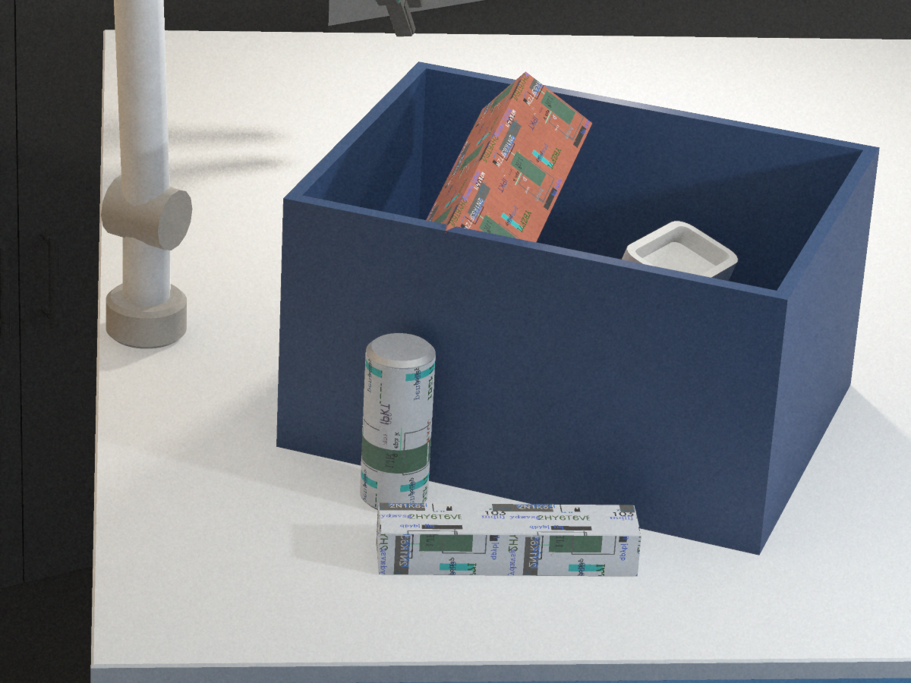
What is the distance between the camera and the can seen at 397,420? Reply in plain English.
About 2.43 meters from the camera.

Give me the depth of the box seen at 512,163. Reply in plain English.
2.48 meters from the camera.

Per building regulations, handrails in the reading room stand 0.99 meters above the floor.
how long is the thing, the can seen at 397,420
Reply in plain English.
It measures roughly 0.13 meters.

